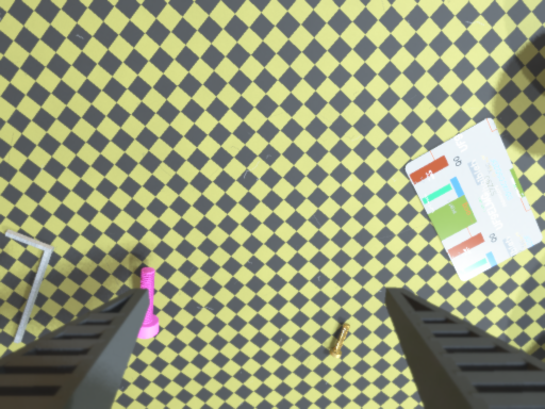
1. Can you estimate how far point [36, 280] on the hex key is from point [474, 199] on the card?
261 millimeters
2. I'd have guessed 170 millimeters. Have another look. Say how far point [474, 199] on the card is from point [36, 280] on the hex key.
261 millimeters
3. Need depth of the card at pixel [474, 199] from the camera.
243 millimeters
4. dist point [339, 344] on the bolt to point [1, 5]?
263 millimeters
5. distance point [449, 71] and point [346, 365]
191 millimeters
